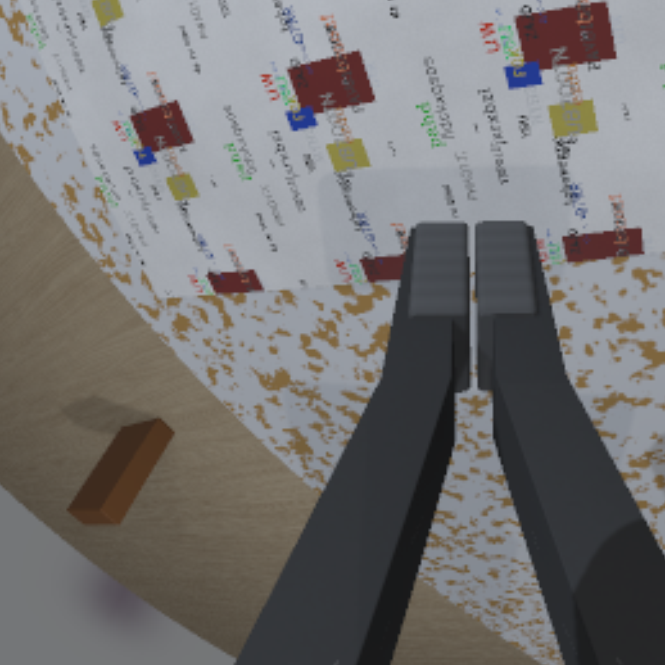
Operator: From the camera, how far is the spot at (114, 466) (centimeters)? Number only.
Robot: 211.6
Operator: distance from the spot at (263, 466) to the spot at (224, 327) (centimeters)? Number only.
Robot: 198.4
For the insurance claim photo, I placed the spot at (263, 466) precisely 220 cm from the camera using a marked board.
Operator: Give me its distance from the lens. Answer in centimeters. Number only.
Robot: 220
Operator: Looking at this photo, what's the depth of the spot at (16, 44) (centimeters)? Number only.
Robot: 19
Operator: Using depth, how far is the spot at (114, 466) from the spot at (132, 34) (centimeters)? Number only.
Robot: 220.8
